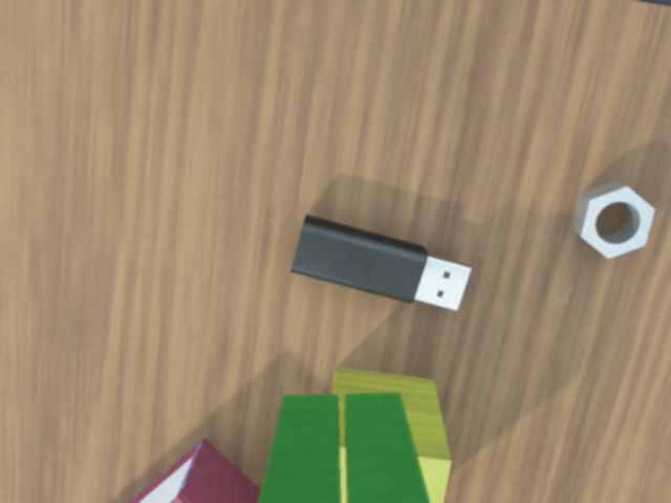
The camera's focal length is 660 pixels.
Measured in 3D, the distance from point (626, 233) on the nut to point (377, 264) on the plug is 64mm.
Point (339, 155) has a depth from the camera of 170mm.
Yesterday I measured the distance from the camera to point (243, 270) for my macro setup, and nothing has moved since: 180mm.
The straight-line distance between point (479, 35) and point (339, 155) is 45mm.
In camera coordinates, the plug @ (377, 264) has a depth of 167mm.
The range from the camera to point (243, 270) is 180mm.
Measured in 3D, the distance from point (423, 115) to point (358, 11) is 30mm.
